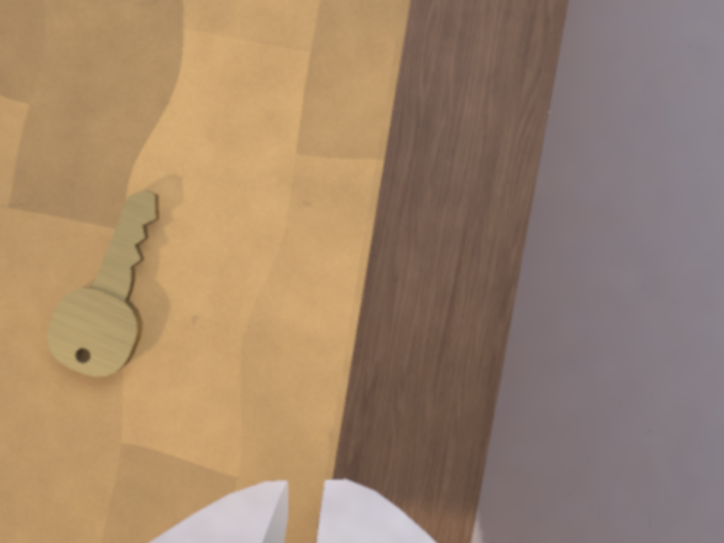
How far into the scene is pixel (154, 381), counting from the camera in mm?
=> 136mm
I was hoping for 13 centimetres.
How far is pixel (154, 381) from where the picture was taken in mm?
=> 136mm
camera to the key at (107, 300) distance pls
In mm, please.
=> 131mm
